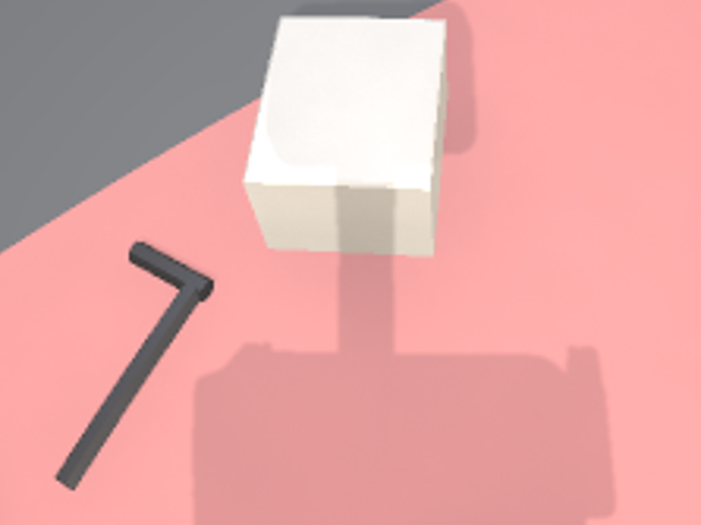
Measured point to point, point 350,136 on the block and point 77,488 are 126 mm apart.
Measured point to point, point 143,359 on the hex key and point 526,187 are 127 mm apart.
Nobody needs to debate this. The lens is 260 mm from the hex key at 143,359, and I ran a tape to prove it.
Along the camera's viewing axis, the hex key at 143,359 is 260 mm out.
